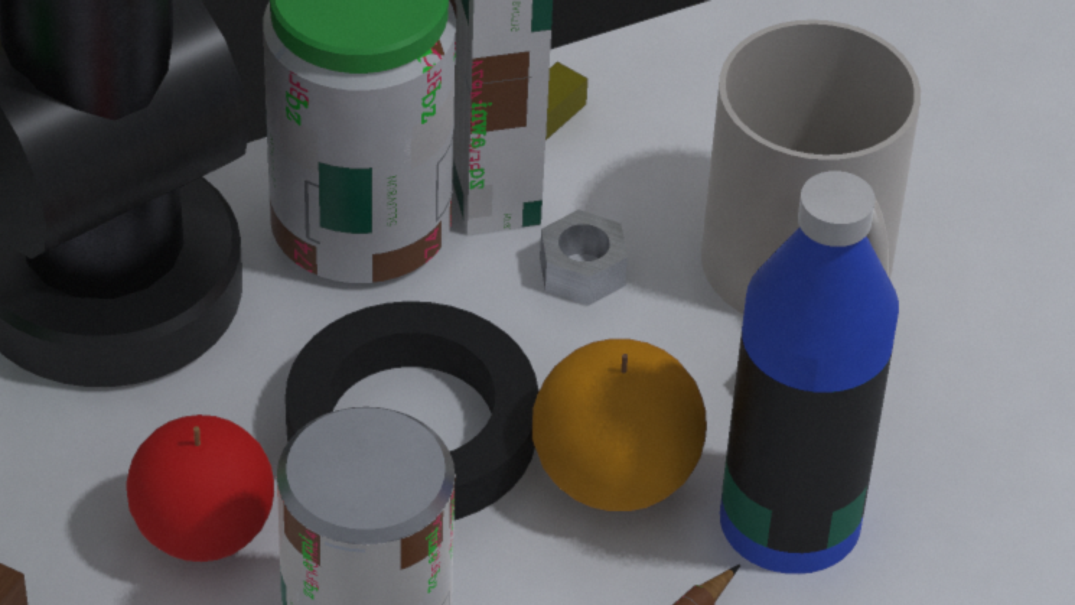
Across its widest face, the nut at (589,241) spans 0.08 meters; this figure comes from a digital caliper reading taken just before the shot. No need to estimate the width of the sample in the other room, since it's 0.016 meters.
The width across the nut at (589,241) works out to 0.08 meters.
